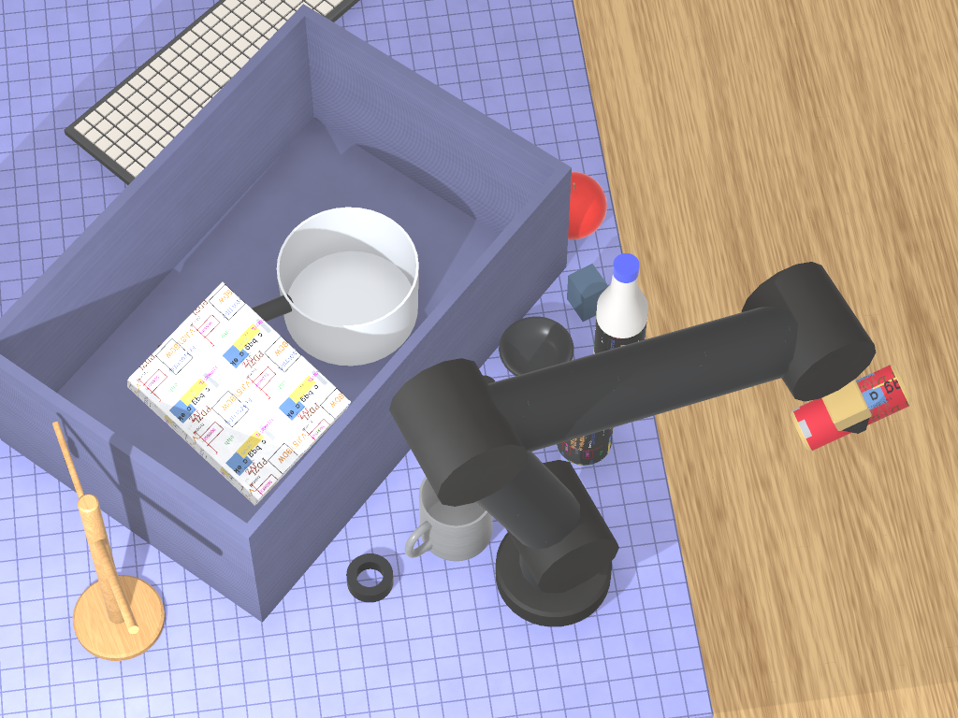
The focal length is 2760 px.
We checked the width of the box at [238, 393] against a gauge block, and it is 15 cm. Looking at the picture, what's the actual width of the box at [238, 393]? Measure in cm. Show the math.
Actual span ≈ 15.0 cm, as given
Answer: 15.0 cm
